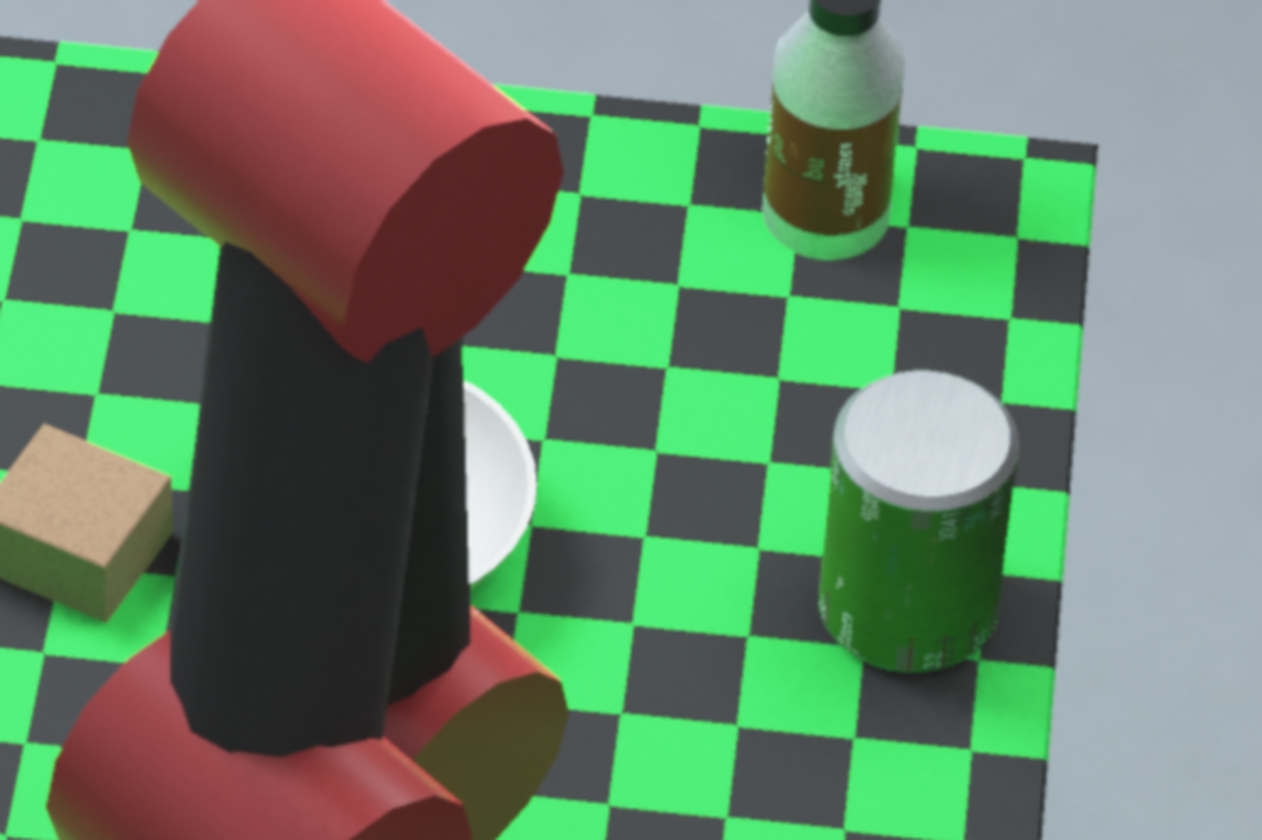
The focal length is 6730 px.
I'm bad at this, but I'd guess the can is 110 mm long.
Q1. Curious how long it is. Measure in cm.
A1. 13 cm

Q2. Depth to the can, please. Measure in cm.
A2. 267 cm

